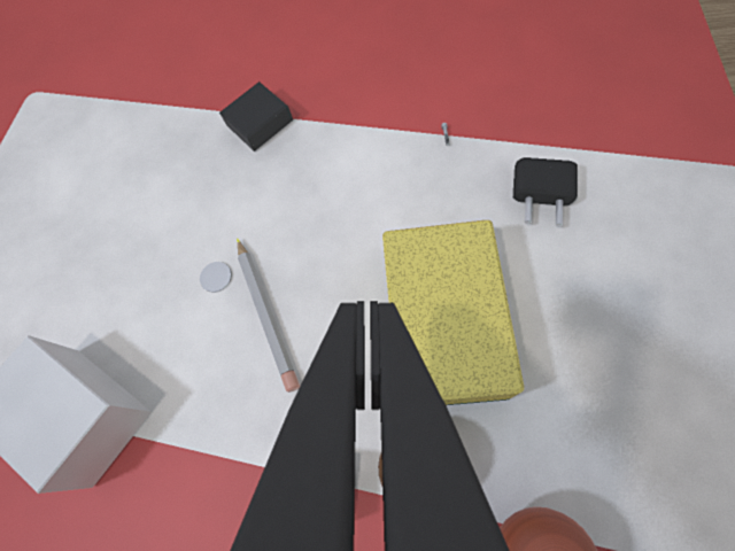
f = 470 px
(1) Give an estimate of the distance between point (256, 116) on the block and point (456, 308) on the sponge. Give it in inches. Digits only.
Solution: 8
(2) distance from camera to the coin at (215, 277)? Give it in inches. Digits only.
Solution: 12.4
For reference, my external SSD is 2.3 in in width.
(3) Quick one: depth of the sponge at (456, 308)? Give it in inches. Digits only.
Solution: 10.1
